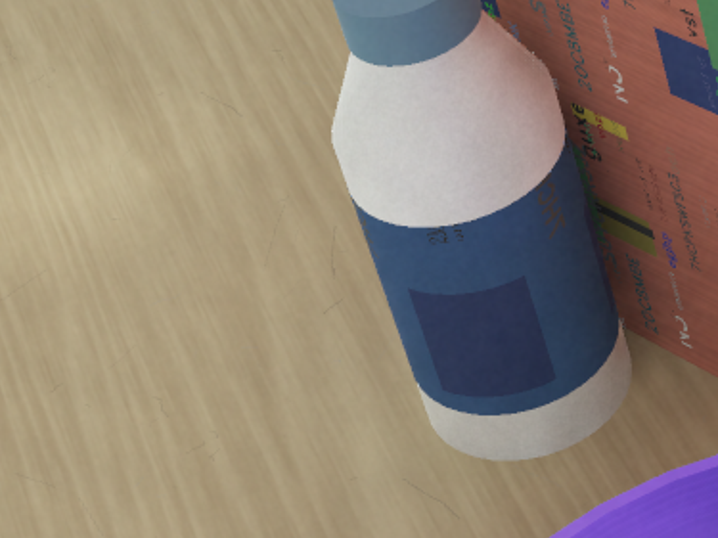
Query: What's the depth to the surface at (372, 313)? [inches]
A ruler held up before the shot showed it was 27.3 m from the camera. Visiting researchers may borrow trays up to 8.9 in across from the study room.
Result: I think there's been a mix-up: it looks like 27.3 in, not 27.3 m.
